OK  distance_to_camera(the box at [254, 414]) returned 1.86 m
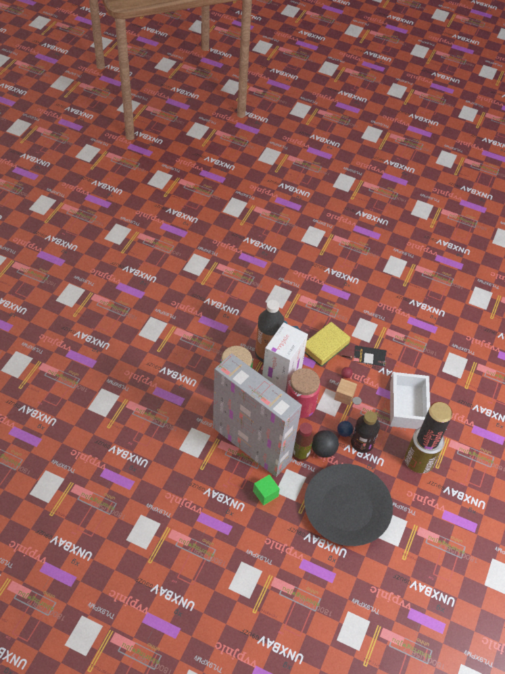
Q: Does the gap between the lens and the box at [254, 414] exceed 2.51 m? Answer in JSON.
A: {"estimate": false}
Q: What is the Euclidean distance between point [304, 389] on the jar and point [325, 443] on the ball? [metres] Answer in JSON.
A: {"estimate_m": 0.14}
